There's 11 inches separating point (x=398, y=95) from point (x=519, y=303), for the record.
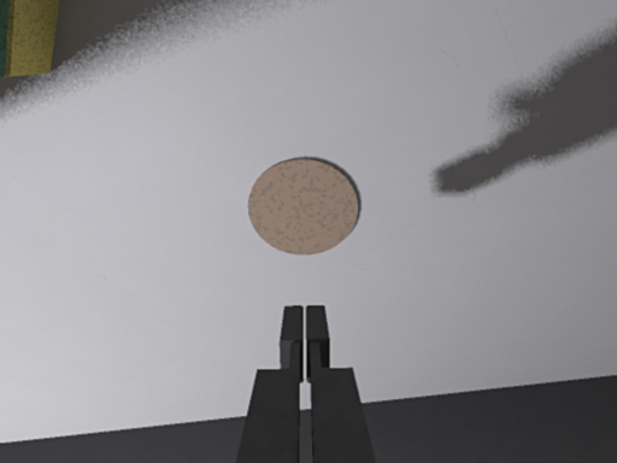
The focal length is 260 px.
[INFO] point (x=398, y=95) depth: 7 inches
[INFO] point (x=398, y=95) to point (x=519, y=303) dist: 11 inches
